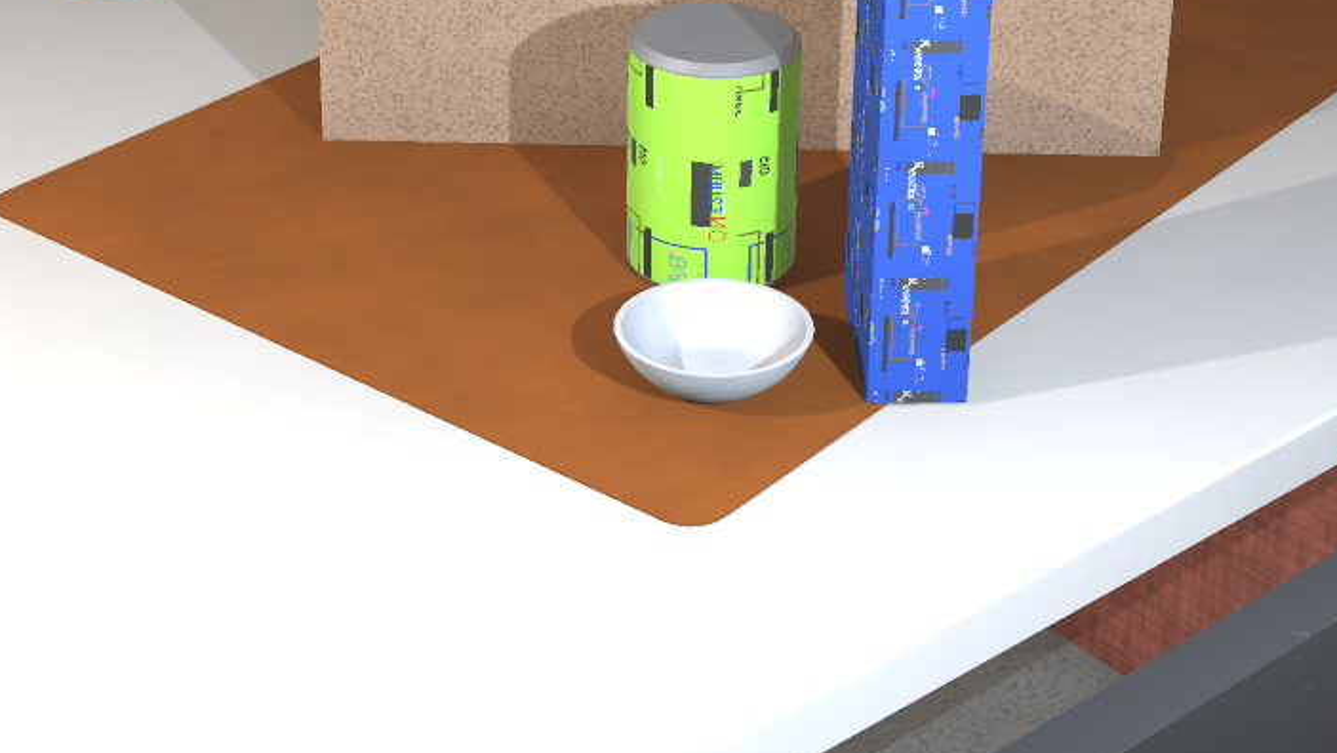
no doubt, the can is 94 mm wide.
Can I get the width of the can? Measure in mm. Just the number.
94

